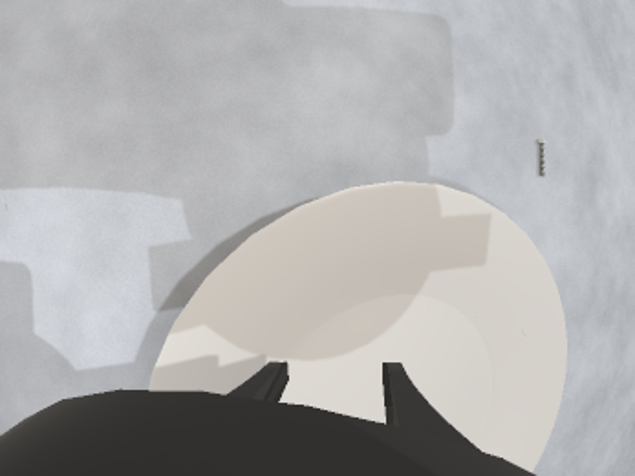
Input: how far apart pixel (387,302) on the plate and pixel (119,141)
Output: The distance from pixel (387,302) on the plate to pixel (119,141) is 13.7 centimeters.
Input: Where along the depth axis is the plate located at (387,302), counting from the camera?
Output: The depth of the plate located at (387,302) is 17.8 centimeters.
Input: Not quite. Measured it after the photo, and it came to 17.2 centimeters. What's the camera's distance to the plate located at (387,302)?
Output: The range from the camera to the plate located at (387,302) is 17.2 centimeters.
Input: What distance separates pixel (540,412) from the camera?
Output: The camera sees pixel (540,412) at a depth of 19.6 centimeters.
